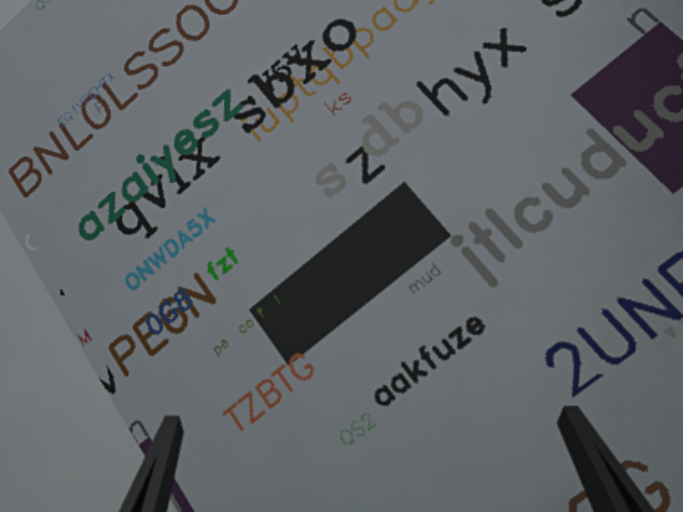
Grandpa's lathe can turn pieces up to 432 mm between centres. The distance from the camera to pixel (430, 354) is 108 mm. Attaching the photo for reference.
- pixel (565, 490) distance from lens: 100 mm
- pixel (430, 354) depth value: 108 mm
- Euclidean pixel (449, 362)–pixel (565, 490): 31 mm
